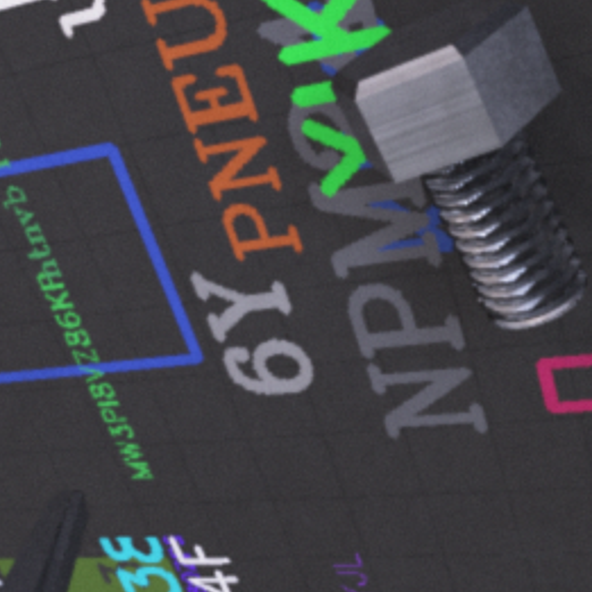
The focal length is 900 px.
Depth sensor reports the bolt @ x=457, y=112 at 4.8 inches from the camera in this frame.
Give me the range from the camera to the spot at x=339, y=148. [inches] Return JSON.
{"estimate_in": 6.4}
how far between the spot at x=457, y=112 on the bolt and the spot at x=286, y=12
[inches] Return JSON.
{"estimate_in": 1.7}
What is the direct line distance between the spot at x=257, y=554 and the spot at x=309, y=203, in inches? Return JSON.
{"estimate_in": 3.9}
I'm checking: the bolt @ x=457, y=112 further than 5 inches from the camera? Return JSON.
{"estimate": false}
